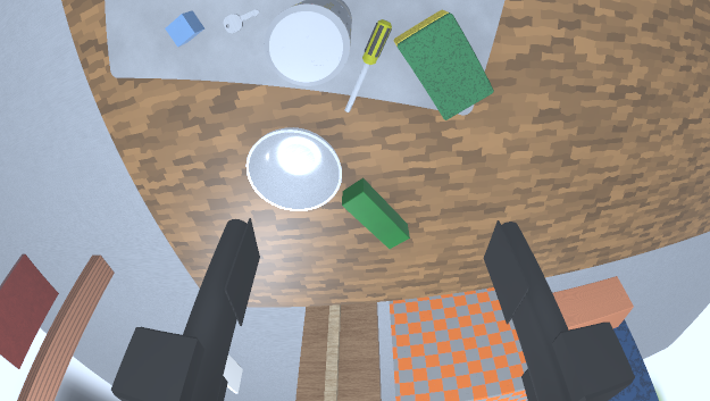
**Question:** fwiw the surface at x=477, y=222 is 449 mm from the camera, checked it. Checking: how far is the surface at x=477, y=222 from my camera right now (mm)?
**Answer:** 449 mm

